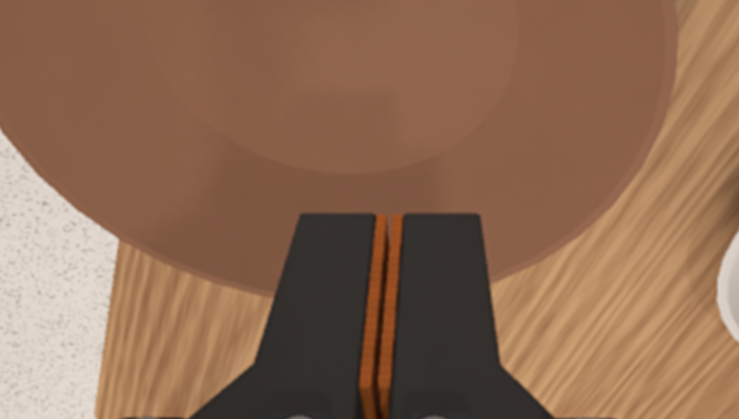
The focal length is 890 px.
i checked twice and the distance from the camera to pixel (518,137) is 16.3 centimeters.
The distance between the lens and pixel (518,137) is 16.3 centimeters.
